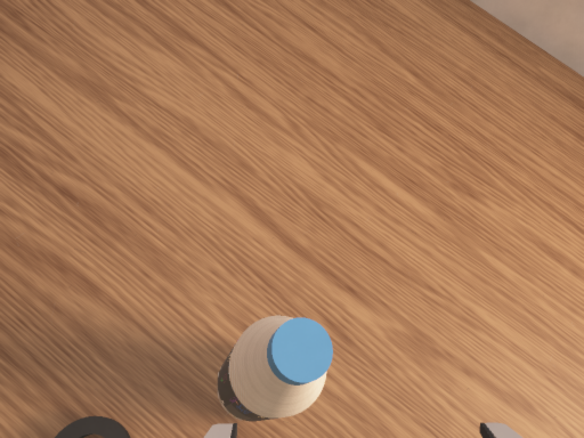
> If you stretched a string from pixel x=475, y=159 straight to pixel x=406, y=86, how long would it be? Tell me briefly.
Somewhere around 127 millimeters.
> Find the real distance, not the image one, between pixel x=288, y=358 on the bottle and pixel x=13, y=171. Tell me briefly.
Just about 324 millimeters.
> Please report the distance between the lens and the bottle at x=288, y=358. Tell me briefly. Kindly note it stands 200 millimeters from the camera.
No need to estimate: it's 200 millimeters.
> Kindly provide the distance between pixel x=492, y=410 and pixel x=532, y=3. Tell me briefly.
I get 575 millimeters.
